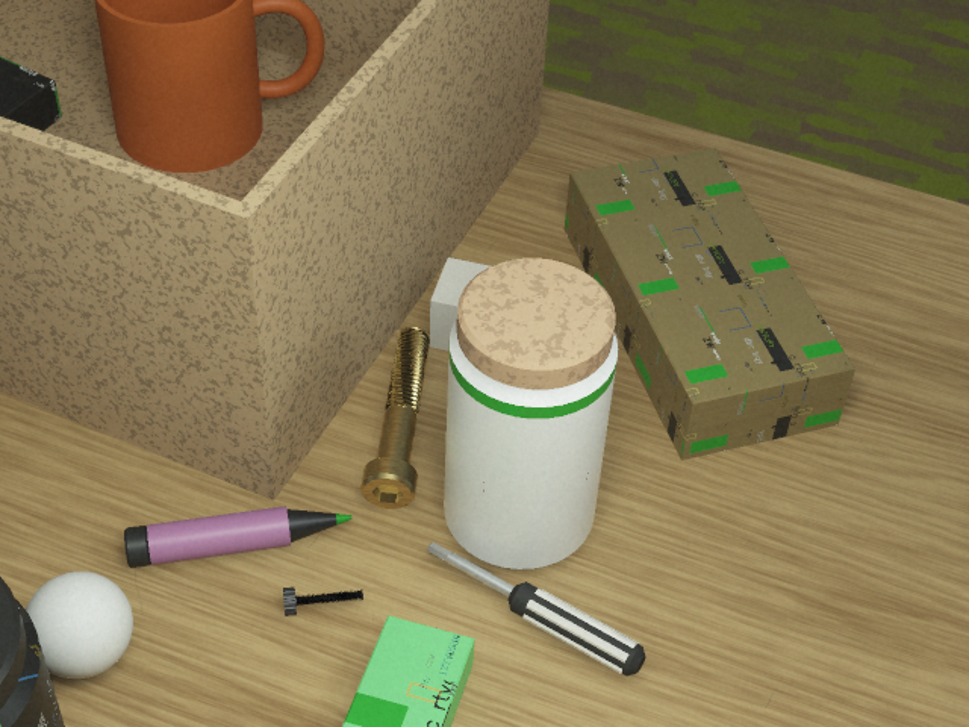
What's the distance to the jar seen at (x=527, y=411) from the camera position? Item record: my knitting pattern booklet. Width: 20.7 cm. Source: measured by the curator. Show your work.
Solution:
Actual span ~ 6.6 cm
Opposite edges: (446, 410), (607, 416)
Span in the image = sqrt((607 - 446)**2 + (416 - 410)**2) = 161 px
Focal length ~ 1580 px
Depth = focal length * actual span / span in the image = 1580 * 6.6 / 161 = 64.8 cm
